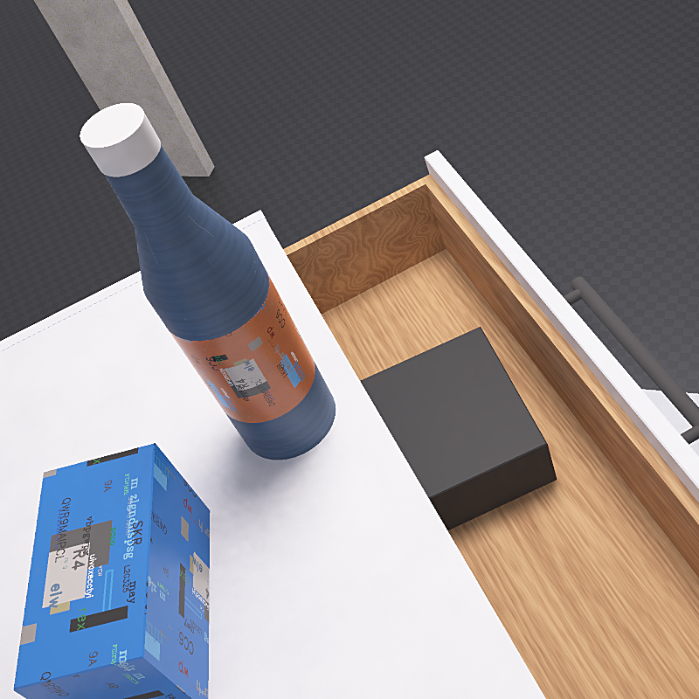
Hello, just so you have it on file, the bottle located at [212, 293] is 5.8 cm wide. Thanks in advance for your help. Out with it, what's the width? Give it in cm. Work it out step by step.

Real span = 5.8 cm (given)
So the width is 5.8 cm.
